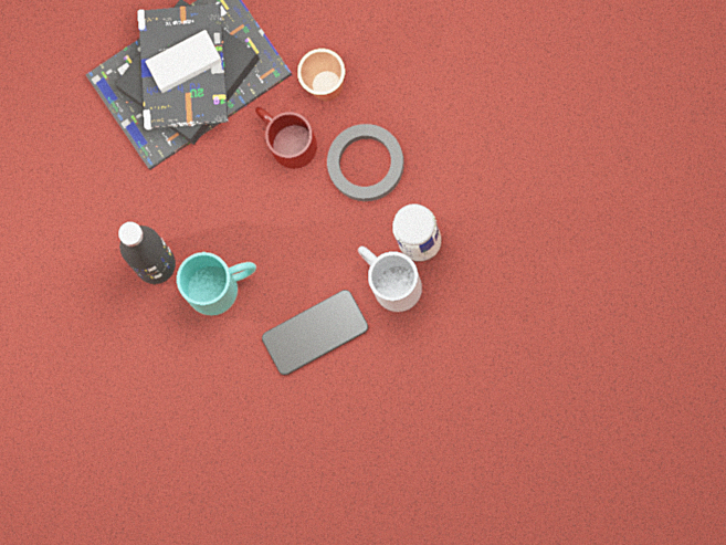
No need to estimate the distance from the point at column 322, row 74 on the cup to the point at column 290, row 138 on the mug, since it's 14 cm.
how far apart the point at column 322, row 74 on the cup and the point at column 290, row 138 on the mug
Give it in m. 0.14 m.
